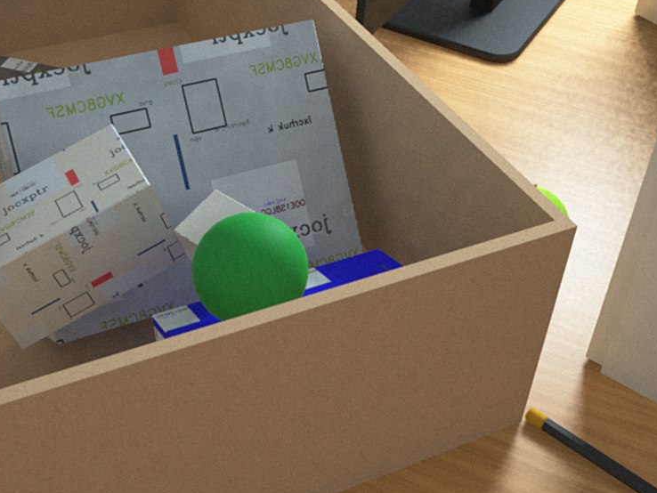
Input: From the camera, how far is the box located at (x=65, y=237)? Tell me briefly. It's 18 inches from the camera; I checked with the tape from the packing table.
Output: Depth: 18 inches.
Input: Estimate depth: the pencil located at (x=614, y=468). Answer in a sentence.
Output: It's 20.1 inches away.
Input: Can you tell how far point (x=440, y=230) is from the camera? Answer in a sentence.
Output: It's 21.5 inches away.
